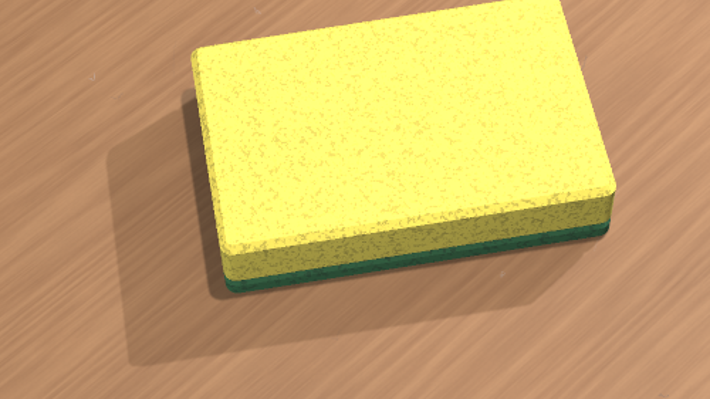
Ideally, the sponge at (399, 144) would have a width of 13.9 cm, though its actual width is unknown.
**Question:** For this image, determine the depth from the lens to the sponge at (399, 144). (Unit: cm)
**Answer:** about 52 cm

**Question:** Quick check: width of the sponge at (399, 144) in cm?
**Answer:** about 7.3 cm

